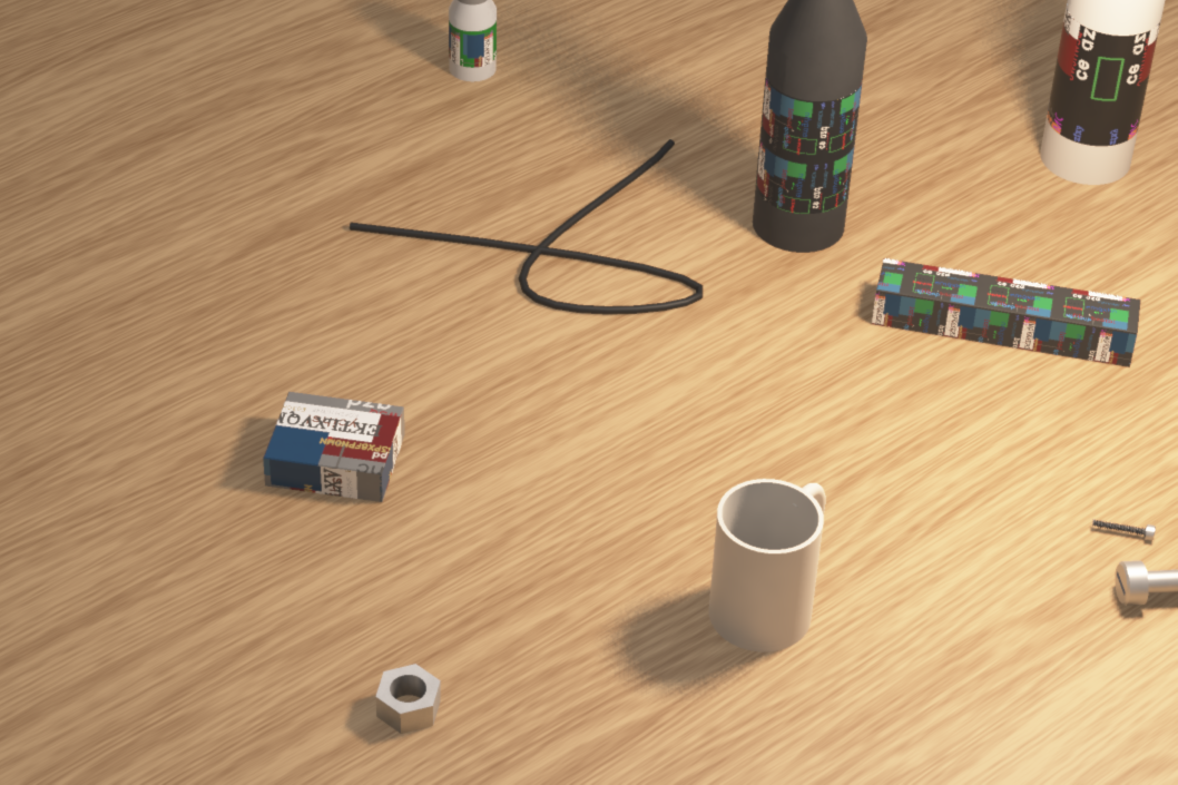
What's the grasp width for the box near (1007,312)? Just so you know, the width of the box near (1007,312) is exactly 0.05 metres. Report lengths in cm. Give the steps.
Real span ≈ 5.0 cm (from the question)
No estimate is needed, so the answer is 5.0 cm.
